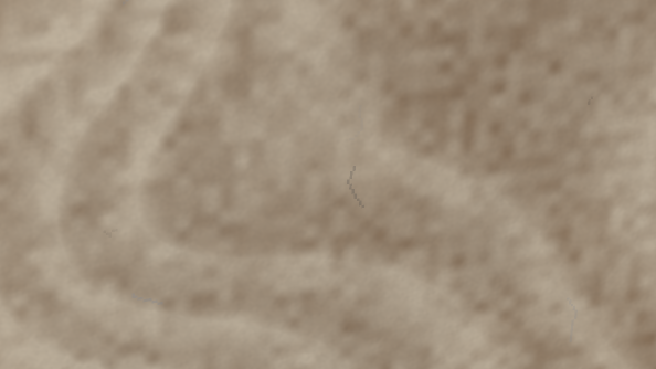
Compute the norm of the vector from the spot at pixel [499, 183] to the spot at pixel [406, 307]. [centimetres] 2.2cm
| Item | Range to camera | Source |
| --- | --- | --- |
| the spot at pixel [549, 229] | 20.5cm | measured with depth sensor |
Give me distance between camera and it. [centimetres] 20.5cm
